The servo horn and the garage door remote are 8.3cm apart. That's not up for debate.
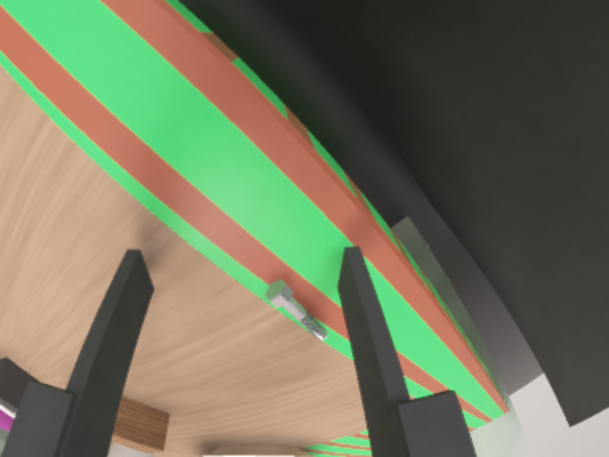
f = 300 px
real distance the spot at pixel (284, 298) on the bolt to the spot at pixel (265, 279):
1.2cm
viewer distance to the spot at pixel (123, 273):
8.8cm
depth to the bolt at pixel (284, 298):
11.7cm
